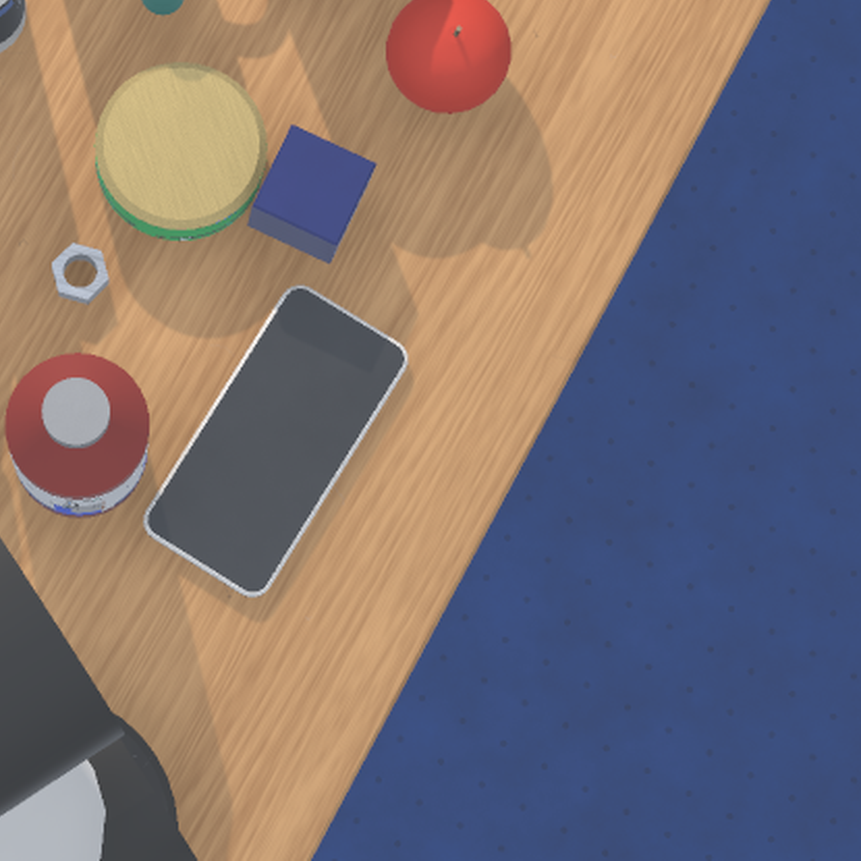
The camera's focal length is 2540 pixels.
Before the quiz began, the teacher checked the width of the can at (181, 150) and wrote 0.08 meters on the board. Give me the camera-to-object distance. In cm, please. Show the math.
Real span ≈ 8.0 cm (as stated)
Edge pixels: (96, 151), (266, 151)
Apparent span = 266 - 96 = 170 px
Distance from the camera = focal length × real span / apparent span = 2540 × 8.0 / 170 = 119.5 cm
